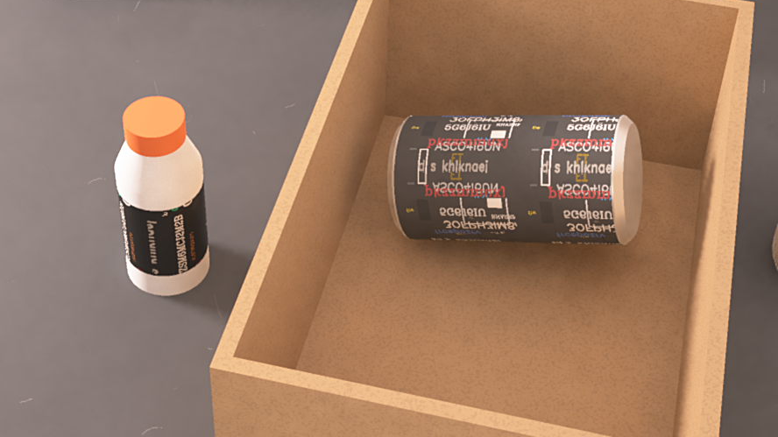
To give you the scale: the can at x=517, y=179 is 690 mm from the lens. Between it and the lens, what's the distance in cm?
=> 69 cm
